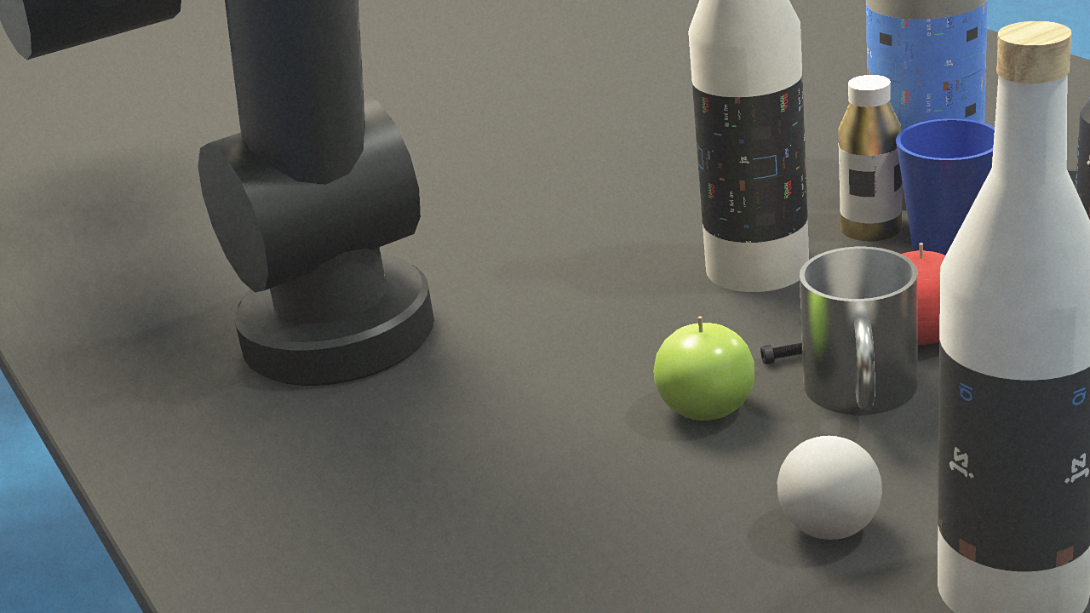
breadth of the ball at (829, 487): 5.5 cm.
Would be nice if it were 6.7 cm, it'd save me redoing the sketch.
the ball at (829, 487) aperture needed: 5.5 cm.
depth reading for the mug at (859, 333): 90.2 cm.
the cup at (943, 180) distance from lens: 107.4 cm.
